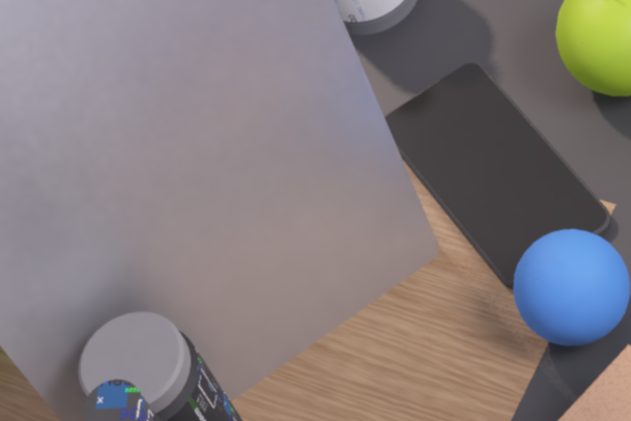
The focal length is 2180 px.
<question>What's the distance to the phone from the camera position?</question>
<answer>1.34 meters</answer>
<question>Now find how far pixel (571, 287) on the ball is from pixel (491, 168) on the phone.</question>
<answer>0.14 meters</answer>
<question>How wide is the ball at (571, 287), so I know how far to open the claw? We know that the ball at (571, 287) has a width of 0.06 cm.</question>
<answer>I think there's been a mix-up: it looks like 0.06 meters, not 0.06 cm.</answer>
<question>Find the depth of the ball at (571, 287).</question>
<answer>1.22 meters</answer>
